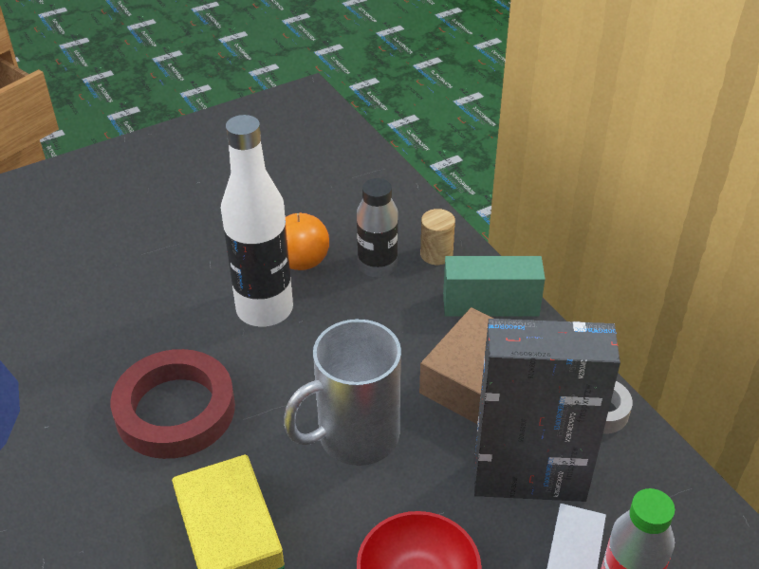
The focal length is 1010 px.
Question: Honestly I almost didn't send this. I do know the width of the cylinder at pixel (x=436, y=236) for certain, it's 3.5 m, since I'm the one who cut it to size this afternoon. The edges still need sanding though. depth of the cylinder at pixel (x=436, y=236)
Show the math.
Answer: 3.5 m can't be right, so I'll go by the picture.
Actual size ≈ 3.5 cm
Edge pixels: (421, 236), (454, 237)
Size in the image = √((454 - 421)² + (237 - 236)²) = 33 px
Distance from the camera = focal length · actual size / size in the image = 1010 · 3.5 / 33 = 107.1 cm
